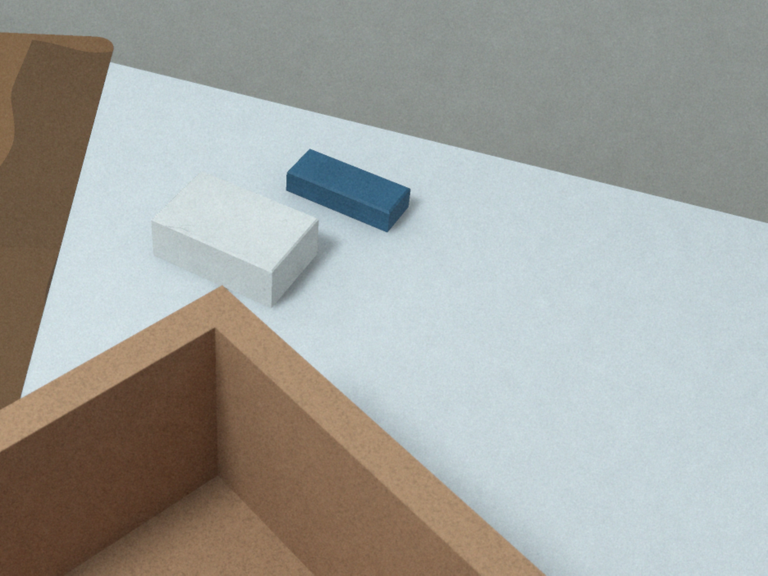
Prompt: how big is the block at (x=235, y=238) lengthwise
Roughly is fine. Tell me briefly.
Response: The span of the block at (x=235, y=238) along its longest direction is 6 centimeters.

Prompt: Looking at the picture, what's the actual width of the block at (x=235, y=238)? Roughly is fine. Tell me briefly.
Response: The width of the block at (x=235, y=238) is 4 centimeters.

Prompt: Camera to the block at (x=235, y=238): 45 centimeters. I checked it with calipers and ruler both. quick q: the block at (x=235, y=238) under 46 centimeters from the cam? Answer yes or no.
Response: yes

